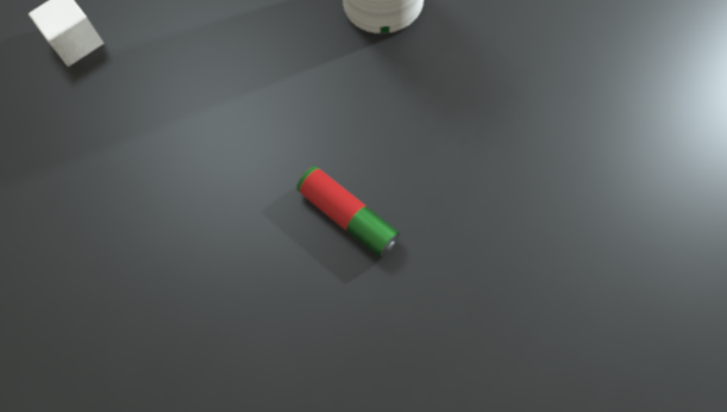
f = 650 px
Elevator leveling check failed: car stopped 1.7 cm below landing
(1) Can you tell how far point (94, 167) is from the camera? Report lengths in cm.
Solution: about 40.7 cm
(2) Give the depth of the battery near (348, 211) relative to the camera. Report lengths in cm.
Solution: about 36.8 cm
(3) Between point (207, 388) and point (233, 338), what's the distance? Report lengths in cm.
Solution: about 3.1 cm
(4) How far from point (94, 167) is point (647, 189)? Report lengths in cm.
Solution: about 33.6 cm
